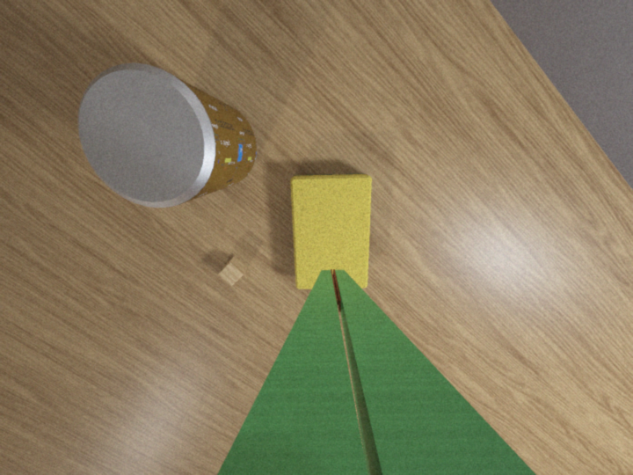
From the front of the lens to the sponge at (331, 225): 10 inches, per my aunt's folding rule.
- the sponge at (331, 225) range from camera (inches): 10
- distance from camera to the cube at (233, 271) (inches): 11
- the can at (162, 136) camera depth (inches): 6
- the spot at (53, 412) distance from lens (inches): 14
